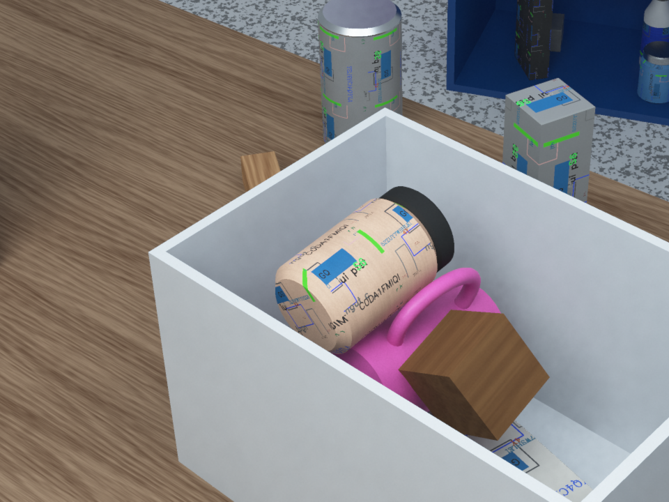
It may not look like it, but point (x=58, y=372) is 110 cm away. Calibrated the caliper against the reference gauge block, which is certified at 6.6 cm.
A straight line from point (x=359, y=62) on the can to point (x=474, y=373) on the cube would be 44.1 cm long.
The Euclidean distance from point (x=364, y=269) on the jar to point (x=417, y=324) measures 8.1 cm.
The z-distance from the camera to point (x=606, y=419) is 100.8 cm.
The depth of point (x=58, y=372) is 110 cm.
